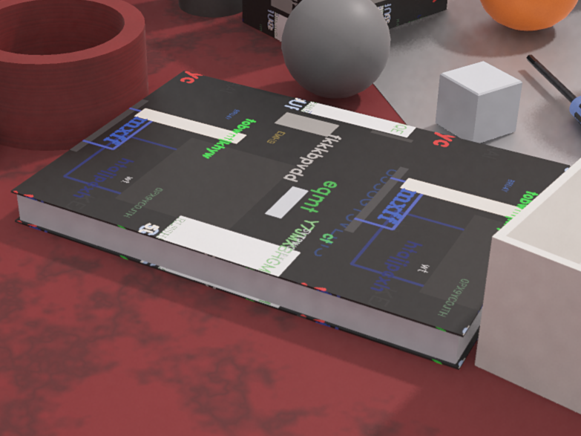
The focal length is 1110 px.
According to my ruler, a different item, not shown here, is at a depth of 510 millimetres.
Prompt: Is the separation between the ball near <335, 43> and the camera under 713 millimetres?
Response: yes

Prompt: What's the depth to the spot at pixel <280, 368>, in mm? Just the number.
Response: 421

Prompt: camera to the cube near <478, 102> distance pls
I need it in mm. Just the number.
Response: 557

